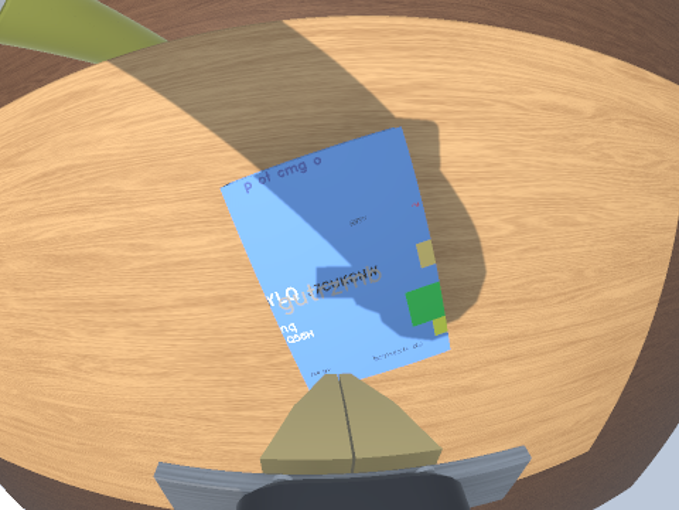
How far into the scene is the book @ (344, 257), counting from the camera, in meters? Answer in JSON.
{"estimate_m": 0.24}

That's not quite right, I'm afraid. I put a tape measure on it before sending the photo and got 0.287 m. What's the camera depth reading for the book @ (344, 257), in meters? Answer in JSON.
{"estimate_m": 0.287}

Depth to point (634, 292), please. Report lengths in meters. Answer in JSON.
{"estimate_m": 0.374}

